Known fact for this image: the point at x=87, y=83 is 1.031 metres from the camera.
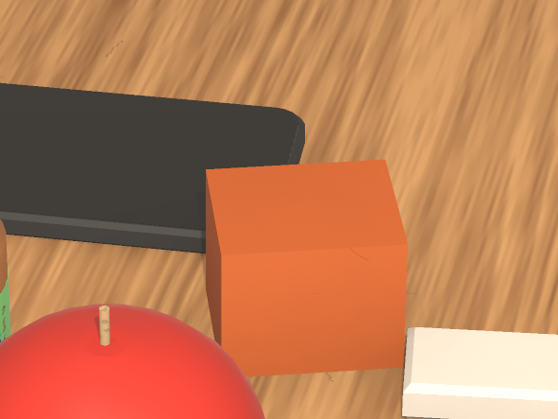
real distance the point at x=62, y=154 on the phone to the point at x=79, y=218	0.035 metres.
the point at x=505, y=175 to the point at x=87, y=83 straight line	0.14 metres.
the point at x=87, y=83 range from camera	1.031 metres.
